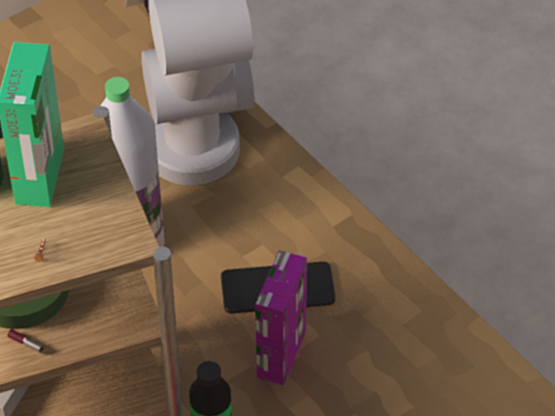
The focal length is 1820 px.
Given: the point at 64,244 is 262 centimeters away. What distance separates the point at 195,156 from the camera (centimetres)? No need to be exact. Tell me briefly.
349 centimeters.
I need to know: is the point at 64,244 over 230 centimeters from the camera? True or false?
true
